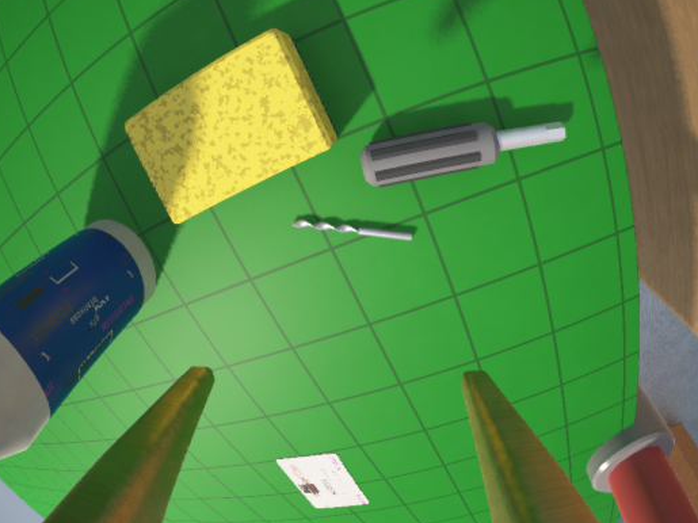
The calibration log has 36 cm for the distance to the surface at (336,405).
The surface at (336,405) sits 36 cm from the camera.
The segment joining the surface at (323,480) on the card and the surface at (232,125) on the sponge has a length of 39.9 cm.
